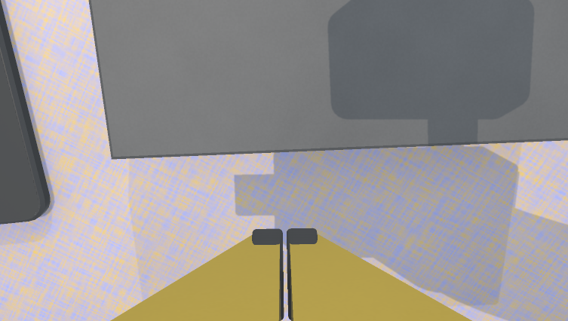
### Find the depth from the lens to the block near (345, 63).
about 6.3 in

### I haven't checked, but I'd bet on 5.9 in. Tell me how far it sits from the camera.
about 6.3 in

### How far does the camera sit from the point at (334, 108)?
about 6.4 in

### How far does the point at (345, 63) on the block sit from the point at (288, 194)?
about 3.3 in

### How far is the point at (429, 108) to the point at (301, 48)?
about 1.8 in

